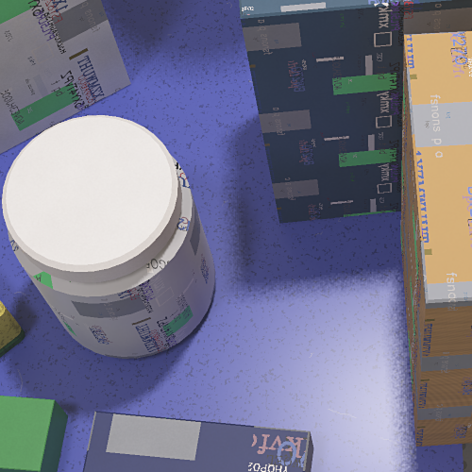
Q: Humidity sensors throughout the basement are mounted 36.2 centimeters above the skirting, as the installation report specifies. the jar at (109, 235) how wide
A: 7 centimeters
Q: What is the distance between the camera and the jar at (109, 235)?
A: 48 centimeters
